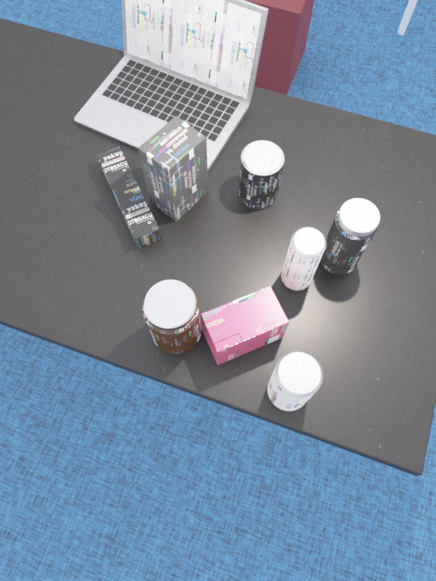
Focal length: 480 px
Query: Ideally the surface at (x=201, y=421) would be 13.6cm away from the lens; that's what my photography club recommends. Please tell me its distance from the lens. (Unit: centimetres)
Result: 157.6cm
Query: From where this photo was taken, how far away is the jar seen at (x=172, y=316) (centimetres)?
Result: 68.1cm
